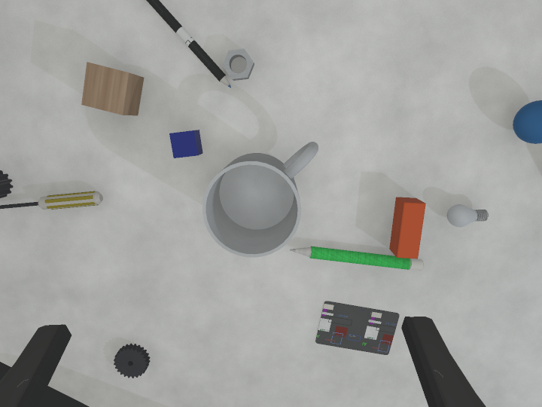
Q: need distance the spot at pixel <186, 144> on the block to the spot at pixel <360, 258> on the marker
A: Looks like 21 cm.
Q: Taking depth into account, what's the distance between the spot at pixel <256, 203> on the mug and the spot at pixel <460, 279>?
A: Around 24 cm, point to point.
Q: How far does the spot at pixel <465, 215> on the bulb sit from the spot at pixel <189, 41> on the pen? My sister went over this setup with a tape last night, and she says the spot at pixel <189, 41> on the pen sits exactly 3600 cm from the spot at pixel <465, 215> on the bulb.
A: About 32 cm, going by the photo. Is 3600 cm a typo?
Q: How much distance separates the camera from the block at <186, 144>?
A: Maybe 35 cm.
